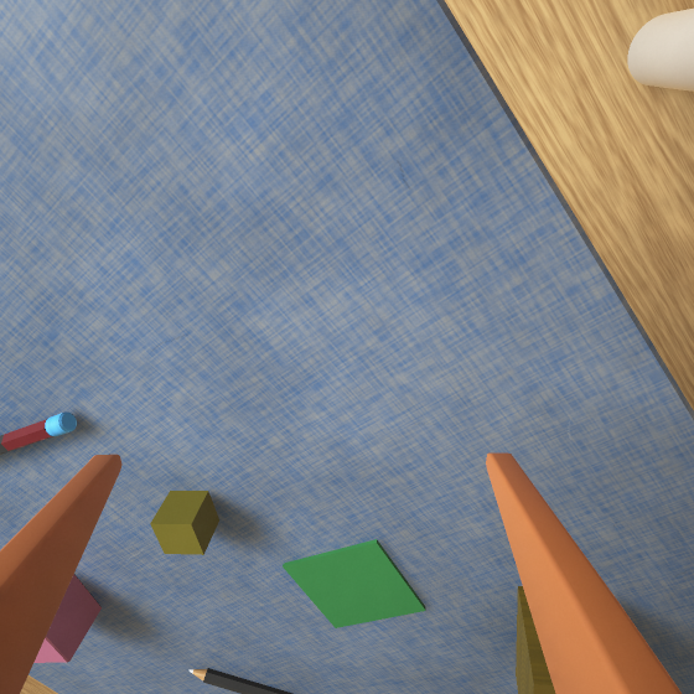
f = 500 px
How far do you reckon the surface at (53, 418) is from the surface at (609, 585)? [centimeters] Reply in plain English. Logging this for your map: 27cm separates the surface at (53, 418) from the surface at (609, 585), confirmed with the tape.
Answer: Straight line: 27cm.
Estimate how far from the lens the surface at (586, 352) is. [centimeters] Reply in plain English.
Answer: 17.9cm from the camera.
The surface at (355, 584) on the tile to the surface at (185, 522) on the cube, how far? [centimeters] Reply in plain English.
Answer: I get 9.5cm.
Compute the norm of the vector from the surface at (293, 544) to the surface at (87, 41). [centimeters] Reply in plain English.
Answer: Straight line: 22.6cm.
